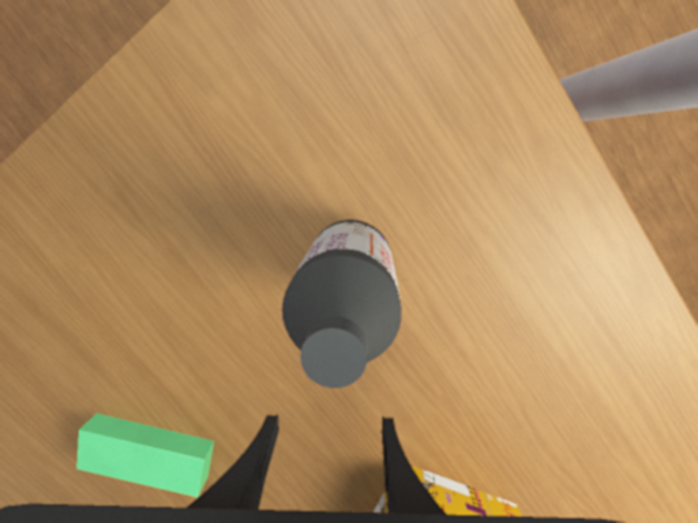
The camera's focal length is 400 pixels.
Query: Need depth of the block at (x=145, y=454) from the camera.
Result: The scene depth at the block at (x=145, y=454) is 37 cm.
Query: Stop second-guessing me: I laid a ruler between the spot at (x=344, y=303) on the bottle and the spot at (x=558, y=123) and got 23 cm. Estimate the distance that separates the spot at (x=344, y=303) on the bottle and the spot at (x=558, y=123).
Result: The 3D distance between the spot at (x=344, y=303) on the bottle and the spot at (x=558, y=123) comes to 23 cm.
